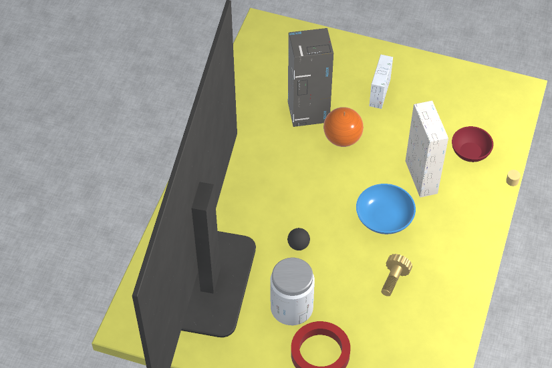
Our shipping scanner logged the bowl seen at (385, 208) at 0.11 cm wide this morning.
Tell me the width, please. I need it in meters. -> Roughly 0.11 m. The 0.11 cm figure must have the wrong number or unit.
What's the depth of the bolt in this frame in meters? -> 2.18 m
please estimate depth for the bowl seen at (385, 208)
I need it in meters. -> 2.29 m
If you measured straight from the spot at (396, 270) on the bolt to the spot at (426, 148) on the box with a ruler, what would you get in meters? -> 0.23 m
